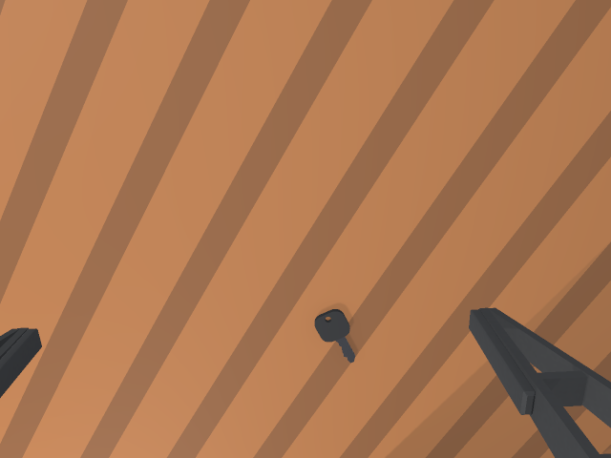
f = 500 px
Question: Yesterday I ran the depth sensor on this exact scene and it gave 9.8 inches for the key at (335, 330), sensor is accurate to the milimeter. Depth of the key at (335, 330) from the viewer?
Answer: 9.8 inches

